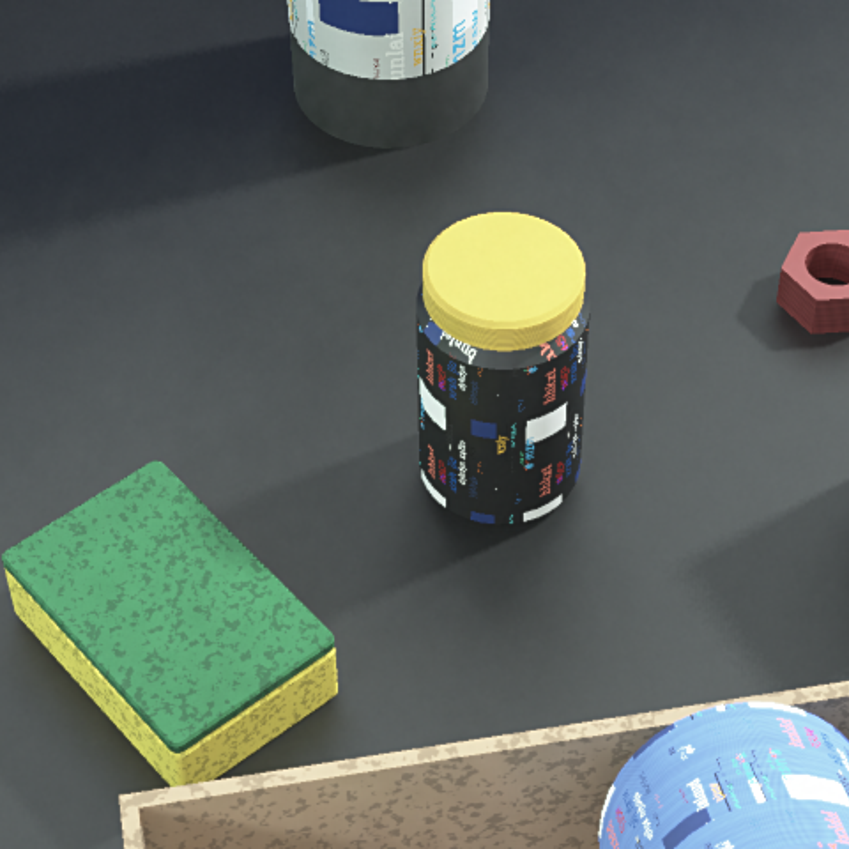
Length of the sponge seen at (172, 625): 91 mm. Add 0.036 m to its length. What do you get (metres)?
Going by the figure you gave, it's 0.127 m.

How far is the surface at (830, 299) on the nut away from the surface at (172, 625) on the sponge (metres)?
It comes to 0.244 m.

